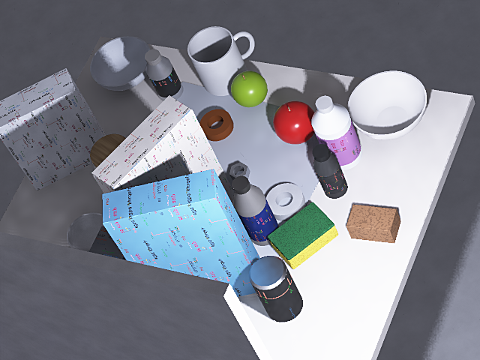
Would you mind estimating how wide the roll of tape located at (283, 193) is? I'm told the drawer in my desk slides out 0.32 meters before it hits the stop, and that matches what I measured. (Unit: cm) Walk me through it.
Depth ≈ 273.3 cm
Edge pixels: (271, 208), (301, 193)
Span in pixels = √((301 − 271)² + (208 − 193)²) = 34 px
Focal length ≈ 1510 px
Physical span = depth × span in pixels ÷ focal length = 273.3 × 34 ÷ 1510 = 6.2 cm
